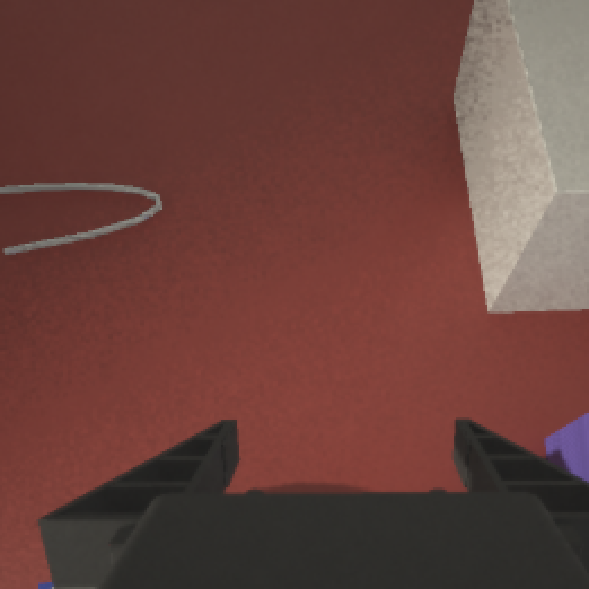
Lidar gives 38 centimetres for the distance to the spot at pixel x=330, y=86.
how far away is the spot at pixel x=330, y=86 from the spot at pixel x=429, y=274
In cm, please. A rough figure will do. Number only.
18
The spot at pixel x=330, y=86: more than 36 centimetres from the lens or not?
Yes
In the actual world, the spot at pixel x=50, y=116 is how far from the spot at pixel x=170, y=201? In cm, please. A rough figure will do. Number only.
13
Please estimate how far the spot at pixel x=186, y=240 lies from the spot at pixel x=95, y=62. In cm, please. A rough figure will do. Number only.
19
